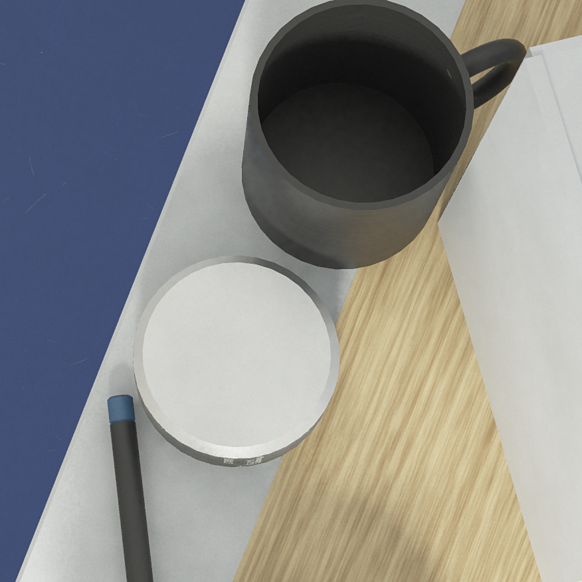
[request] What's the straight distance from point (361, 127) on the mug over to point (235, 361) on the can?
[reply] around 128 millimetres
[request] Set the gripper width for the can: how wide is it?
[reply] around 84 millimetres
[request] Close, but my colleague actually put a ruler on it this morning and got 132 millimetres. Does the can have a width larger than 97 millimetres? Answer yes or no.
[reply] yes
